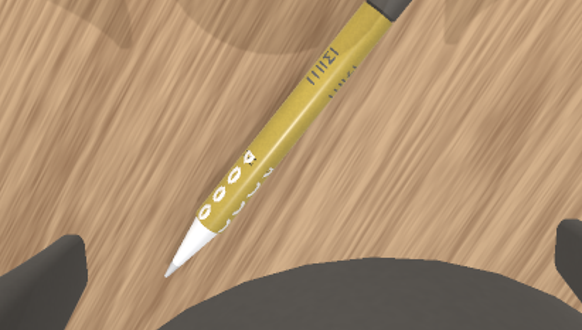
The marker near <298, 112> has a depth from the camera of 17.7 cm.
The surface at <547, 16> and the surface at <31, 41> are 17.1 cm apart.
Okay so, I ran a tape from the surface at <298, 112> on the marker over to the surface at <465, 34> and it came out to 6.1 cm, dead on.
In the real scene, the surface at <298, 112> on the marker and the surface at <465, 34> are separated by 6.1 cm, point to point.
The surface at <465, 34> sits 17.9 cm from the camera.
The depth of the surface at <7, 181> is 19.6 cm.
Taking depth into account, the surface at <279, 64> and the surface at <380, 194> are 5.8 cm apart.
